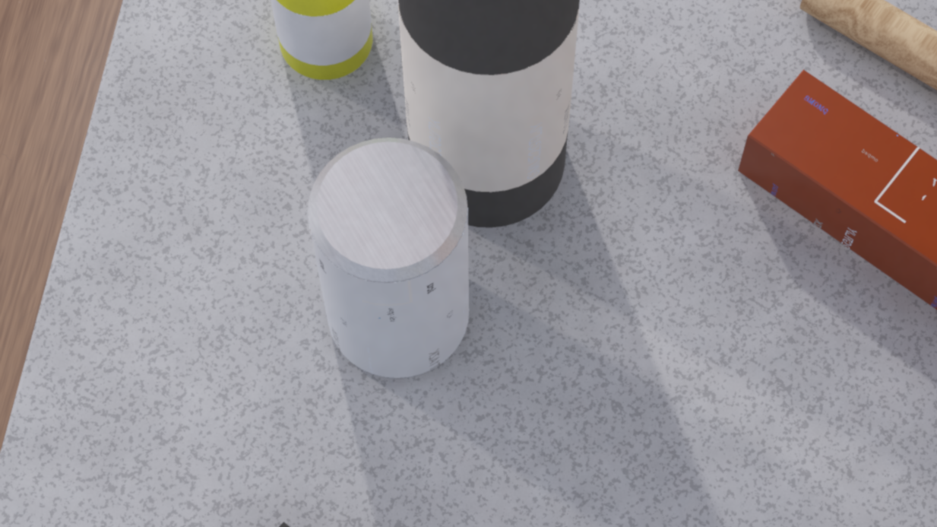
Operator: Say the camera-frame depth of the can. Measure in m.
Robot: 0.785
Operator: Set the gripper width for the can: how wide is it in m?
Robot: 0.063
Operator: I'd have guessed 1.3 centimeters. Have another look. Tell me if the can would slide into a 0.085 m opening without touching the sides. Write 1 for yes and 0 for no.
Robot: 1
